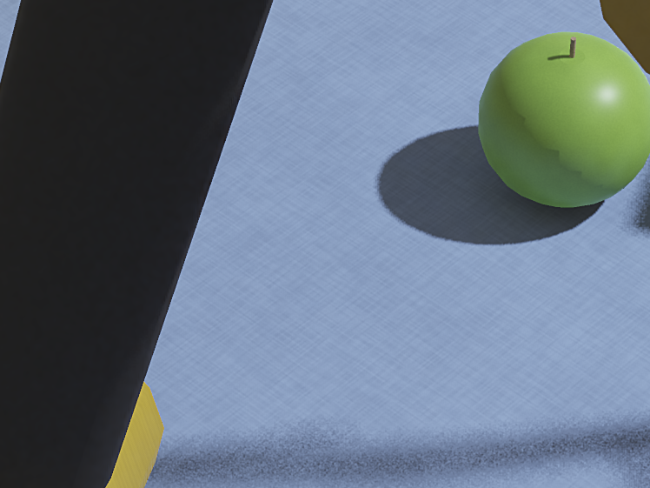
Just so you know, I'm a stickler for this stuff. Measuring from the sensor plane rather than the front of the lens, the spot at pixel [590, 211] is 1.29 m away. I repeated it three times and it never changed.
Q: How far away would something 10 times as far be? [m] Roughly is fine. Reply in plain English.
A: That comes to 12.9 m.
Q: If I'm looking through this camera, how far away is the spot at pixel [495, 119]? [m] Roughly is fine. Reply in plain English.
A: That's 1.26 m.
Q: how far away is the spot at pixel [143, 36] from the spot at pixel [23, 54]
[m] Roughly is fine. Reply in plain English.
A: 0.05 m
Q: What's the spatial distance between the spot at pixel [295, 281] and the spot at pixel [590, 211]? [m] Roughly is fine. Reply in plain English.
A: It comes to 0.14 m.
